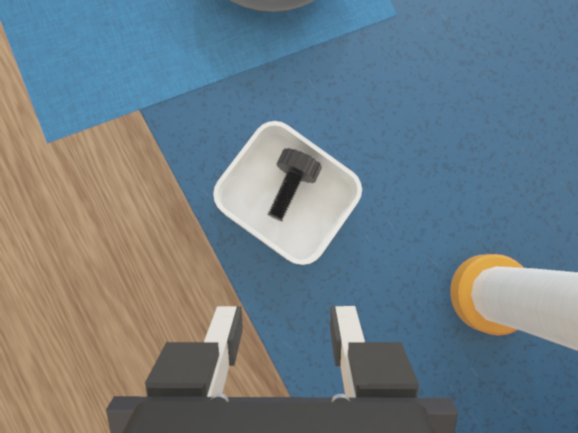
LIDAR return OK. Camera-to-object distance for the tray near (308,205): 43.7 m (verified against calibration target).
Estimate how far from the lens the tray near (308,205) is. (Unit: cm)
It looks closer to 43.7 centimetres, so I'd double-check that 43.7 m.
